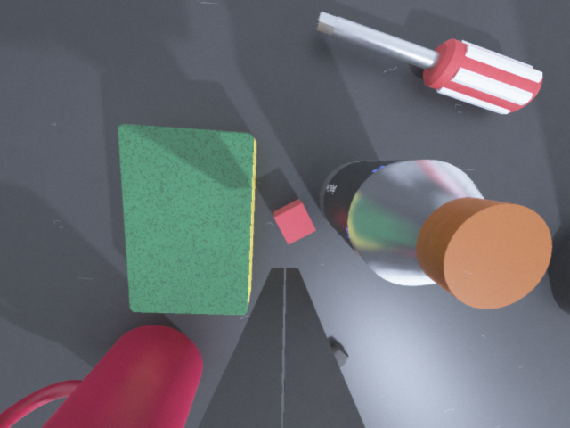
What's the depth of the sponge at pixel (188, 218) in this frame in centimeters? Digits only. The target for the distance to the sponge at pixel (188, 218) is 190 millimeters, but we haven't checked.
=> 14.6
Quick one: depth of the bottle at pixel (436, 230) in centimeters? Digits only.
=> 7.1
